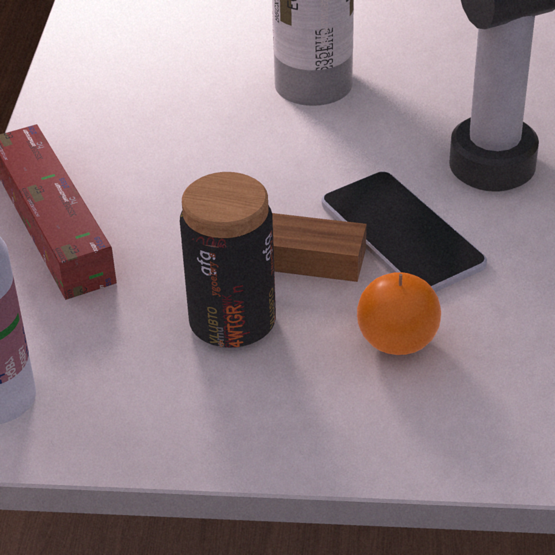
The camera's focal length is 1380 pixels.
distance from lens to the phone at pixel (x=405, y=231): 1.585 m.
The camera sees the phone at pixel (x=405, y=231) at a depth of 1.585 m.
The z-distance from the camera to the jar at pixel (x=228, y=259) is 1.373 m.
